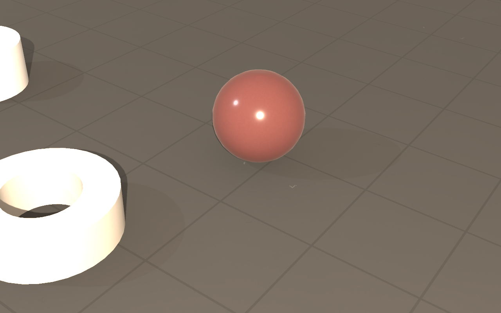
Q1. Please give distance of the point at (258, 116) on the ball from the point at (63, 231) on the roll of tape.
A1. 9.4 cm or so.

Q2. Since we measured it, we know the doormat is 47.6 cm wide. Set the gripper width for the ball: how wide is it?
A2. Looks like 4.1 cm.

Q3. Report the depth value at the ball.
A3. 26.6 cm or so.

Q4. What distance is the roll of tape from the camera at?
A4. Somewhere near 22.3 cm.

